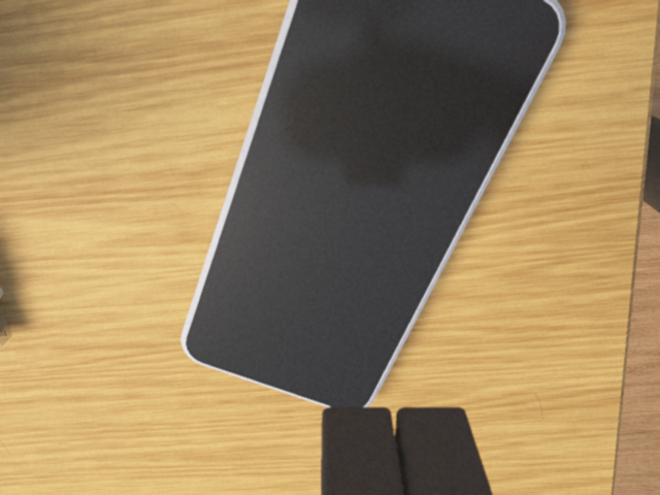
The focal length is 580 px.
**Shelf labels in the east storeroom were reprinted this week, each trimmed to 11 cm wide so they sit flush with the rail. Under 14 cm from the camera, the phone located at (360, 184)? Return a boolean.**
false

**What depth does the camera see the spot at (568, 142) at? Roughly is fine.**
17 cm

